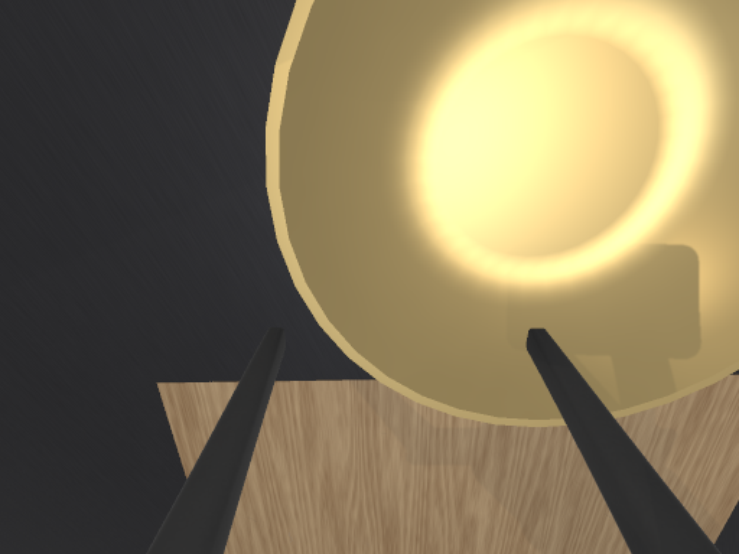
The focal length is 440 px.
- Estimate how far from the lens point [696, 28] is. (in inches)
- 4.4 inches
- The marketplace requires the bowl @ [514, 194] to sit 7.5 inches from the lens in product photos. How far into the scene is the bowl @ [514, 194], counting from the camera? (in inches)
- 5.3 inches
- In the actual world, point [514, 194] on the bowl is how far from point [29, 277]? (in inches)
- 6.5 inches
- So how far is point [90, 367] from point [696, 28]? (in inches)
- 8.8 inches
